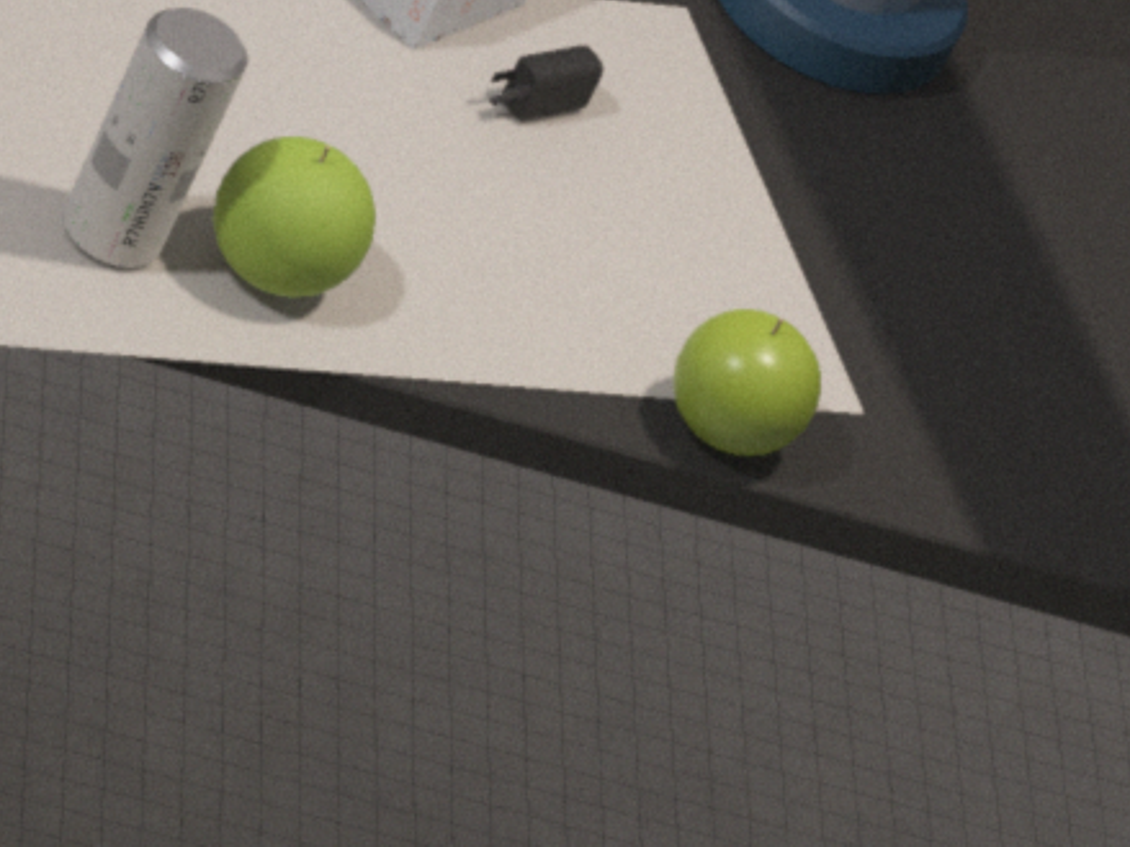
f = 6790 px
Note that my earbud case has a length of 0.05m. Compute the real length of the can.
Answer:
approx. 0.14m
